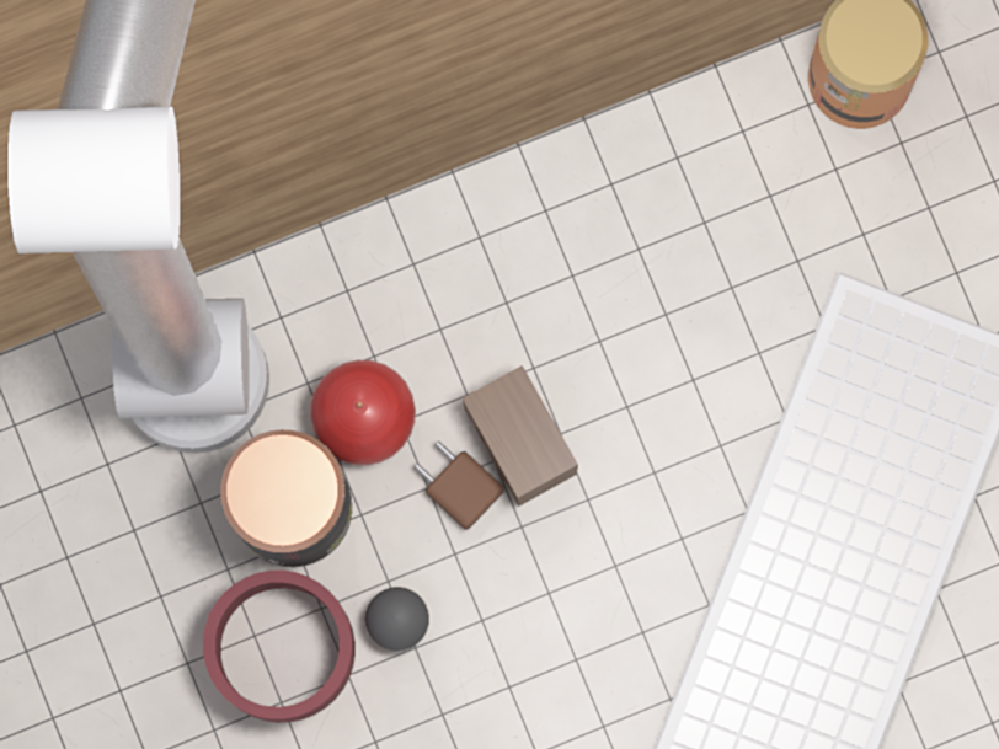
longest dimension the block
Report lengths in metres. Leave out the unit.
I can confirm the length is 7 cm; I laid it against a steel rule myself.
0.07
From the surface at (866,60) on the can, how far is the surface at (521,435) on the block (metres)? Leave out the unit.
0.29
